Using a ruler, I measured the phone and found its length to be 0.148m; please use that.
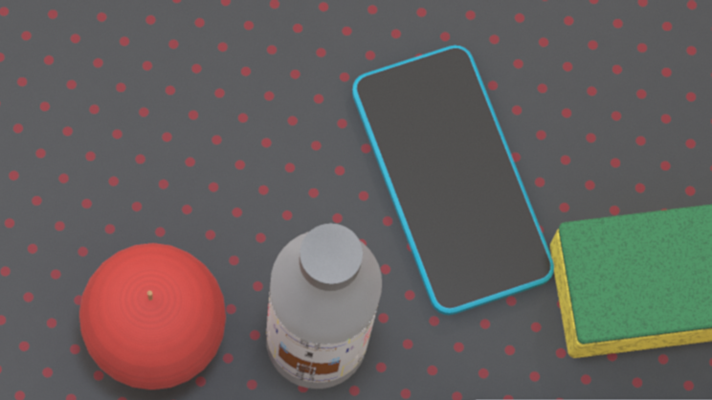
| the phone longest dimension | 0.148m |
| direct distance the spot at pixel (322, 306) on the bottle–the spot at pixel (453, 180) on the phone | 0.184m |
